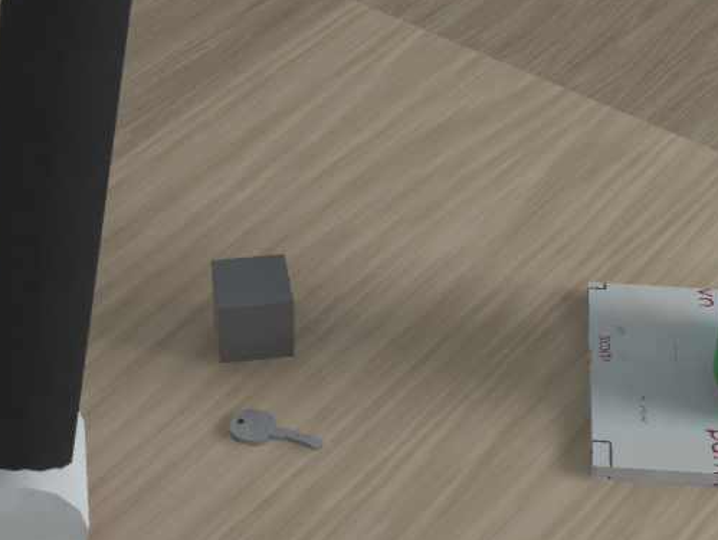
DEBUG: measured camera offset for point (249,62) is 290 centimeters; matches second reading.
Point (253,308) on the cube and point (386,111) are 24.3 centimeters apart.
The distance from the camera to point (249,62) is 290 centimeters.
